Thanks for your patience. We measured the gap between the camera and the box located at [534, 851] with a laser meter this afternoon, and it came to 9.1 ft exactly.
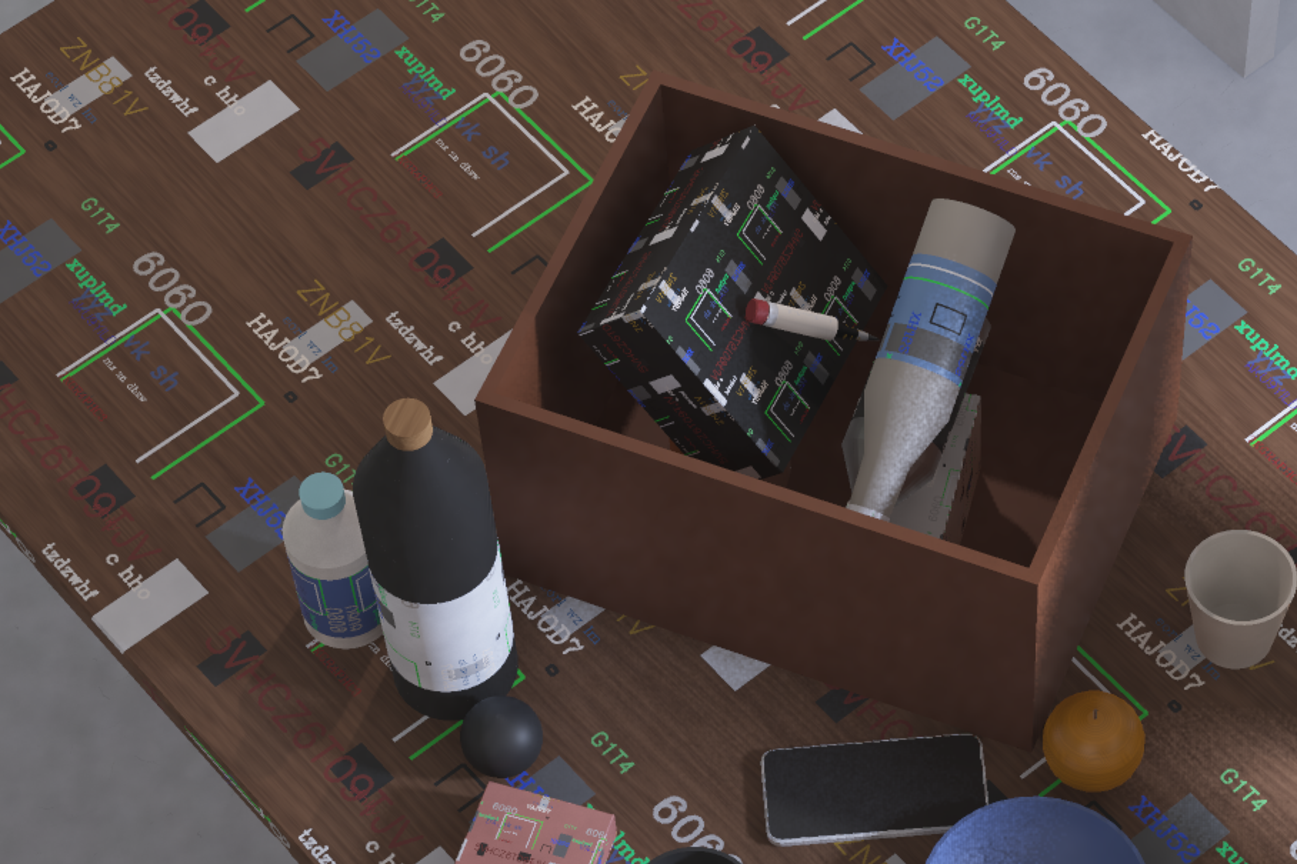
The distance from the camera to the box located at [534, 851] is 9.1 ft.
